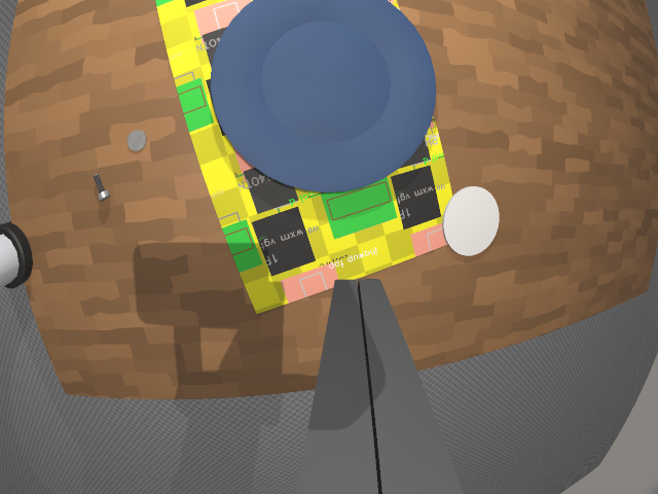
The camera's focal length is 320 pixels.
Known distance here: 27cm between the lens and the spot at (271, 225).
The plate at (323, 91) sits 25cm from the camera.
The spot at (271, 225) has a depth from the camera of 27cm.
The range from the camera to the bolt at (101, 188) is 23cm.
